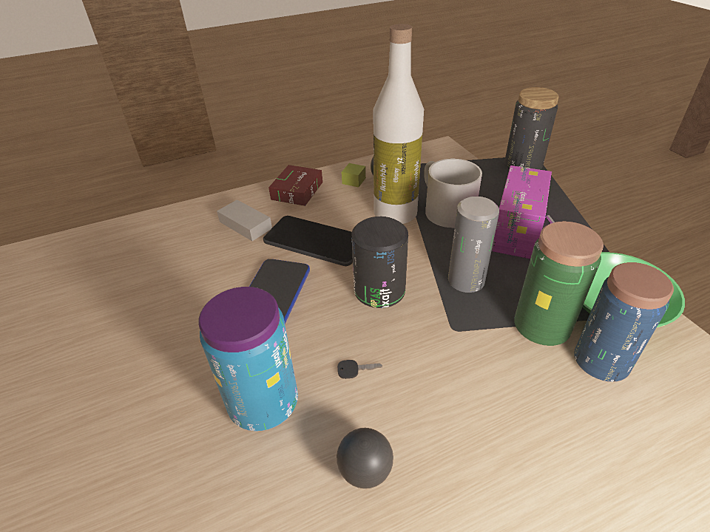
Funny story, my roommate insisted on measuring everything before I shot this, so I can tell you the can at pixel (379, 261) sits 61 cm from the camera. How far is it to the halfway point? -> 30.5 cm.
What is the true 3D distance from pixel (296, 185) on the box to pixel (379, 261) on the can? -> Approx. 32.5 cm.
